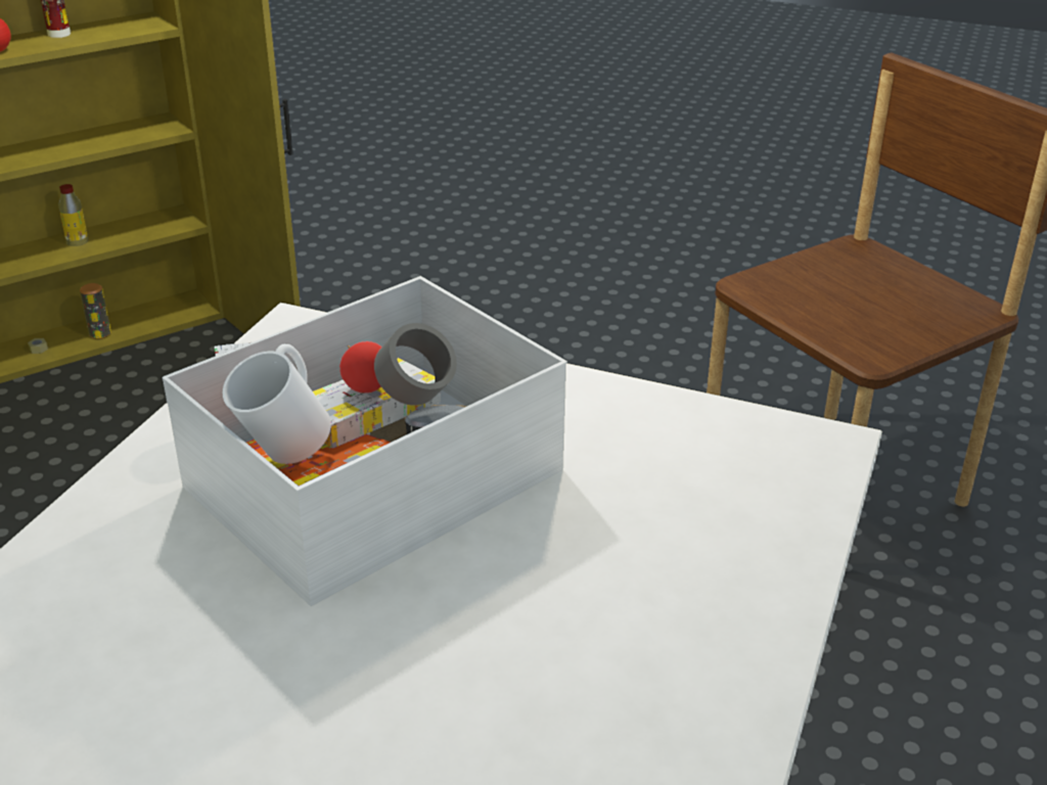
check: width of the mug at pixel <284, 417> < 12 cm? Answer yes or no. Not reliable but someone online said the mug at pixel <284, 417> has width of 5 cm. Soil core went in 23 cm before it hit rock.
yes

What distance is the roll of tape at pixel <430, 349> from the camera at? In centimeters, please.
161 cm

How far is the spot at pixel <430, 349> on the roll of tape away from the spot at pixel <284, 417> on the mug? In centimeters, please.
24 cm

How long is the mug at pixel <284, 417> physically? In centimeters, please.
14 cm

